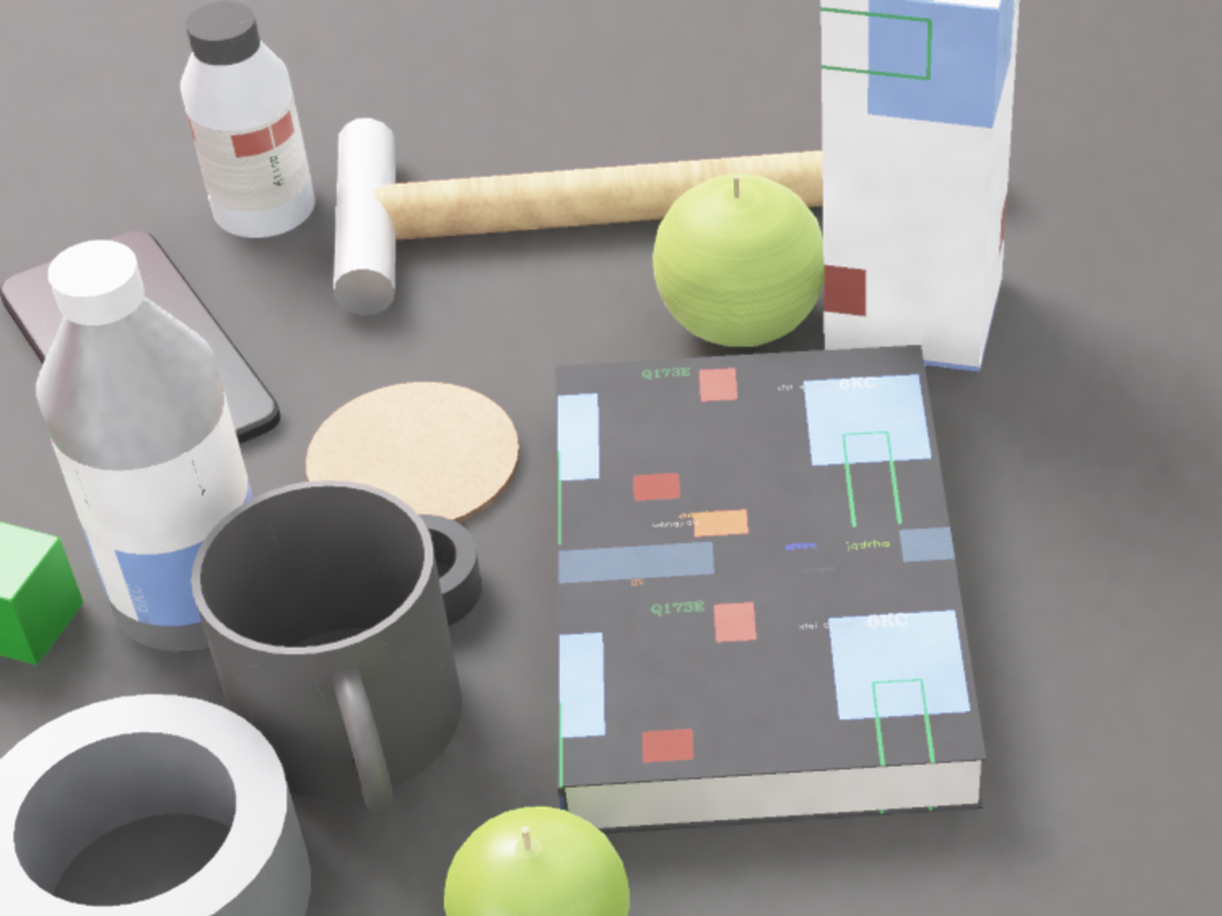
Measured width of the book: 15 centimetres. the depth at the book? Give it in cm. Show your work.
Physical size ~ 15.0 cm (as stated)
Edge pixels: (557, 601), (956, 577)
Size in the image = sqrt((956 - 557)**2 + (601 - 577)**2) = 400 px
Focal length ~ 2340 px
Depth = focal length * physical size / size in the image = 2340 * 15.0 / 400 = 87.8 cm
